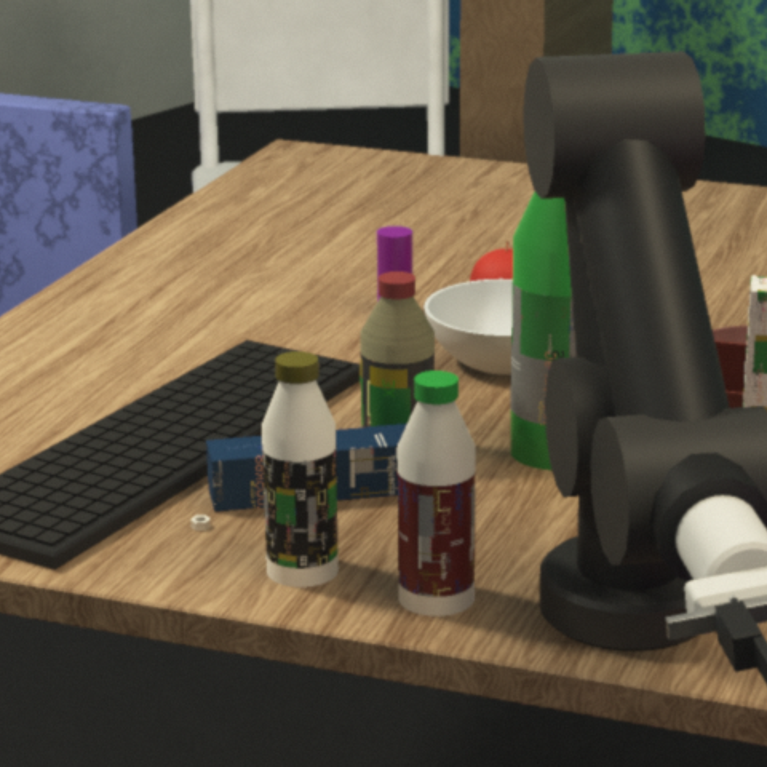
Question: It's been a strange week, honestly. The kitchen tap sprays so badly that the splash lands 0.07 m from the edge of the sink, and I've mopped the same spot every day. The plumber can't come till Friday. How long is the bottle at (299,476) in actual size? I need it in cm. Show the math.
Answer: Depth ≈ 149.2 cm
Edges: (297, 352), (302, 585)
Apparent size = √((302 − 297)² + (585 − 352)²) = 233 px
Focal length ≈ 2100 px
Actual size = depth × apparent size / focal length = 149.2 × 233 / 2100 = 16.6 cm
